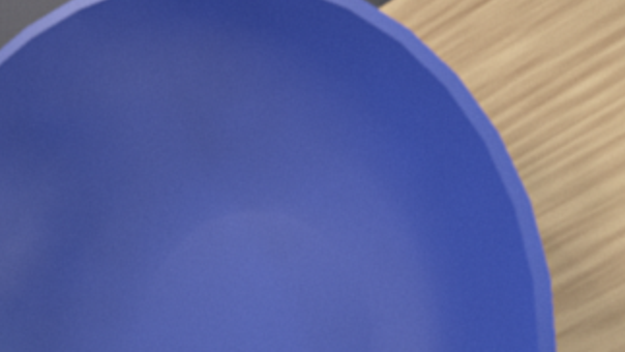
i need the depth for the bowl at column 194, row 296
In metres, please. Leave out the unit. 0.187
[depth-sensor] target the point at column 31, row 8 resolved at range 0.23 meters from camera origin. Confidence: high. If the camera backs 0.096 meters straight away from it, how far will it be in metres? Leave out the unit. 0.326
